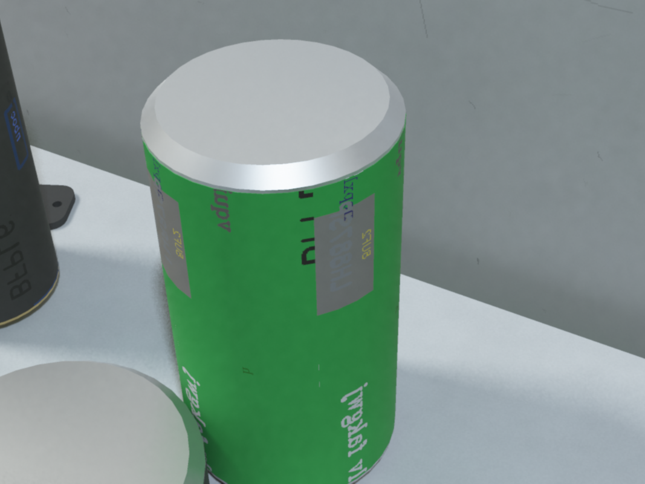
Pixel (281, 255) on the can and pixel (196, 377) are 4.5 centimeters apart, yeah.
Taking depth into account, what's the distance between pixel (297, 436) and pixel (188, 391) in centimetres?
It comes to 2.6 centimeters.
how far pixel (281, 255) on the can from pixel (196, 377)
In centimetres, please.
I'll go with the given 4.5 centimeters.
